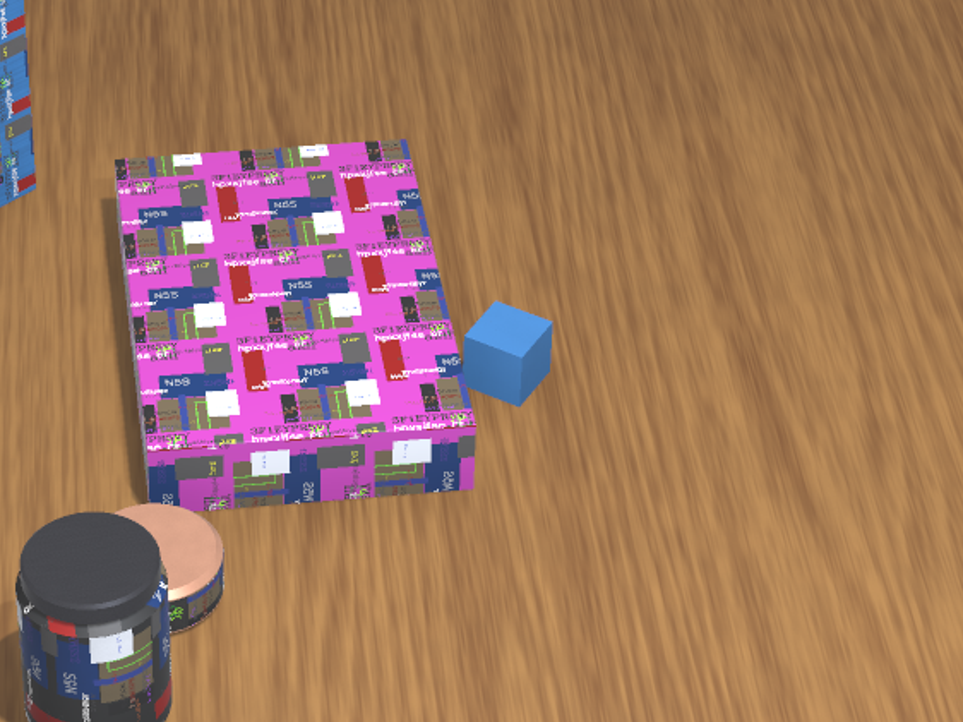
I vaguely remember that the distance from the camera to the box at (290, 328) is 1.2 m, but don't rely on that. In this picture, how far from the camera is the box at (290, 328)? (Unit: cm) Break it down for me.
True span ~ 20.5 cm
Opposite edges: (130, 337), (448, 312)
Span in the image = sqrt((448 - 130)**2 + (337 - 312)**2) = 319 px
Focal length ~ 3090 px
Distance from the camera = focal length * true span / span in the image = 3090 * 20.5 / 319 = 198.6 cm
